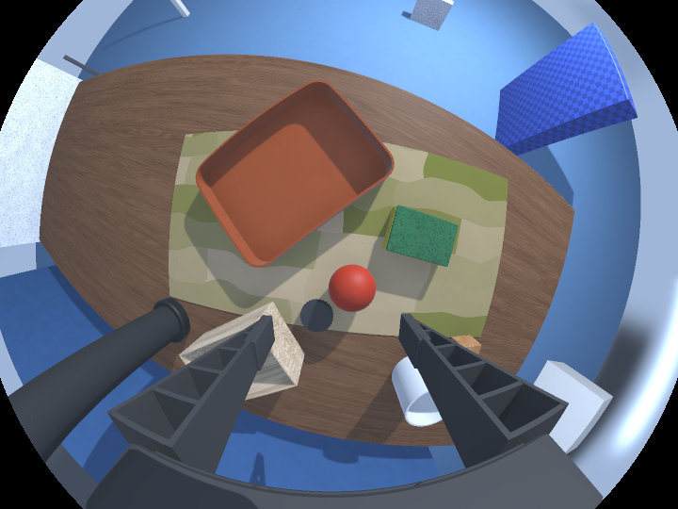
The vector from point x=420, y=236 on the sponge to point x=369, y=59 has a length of 133.8cm.
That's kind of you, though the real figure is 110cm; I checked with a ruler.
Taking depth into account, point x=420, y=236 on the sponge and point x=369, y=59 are 110cm apart.
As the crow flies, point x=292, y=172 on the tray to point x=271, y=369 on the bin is 27.1cm.
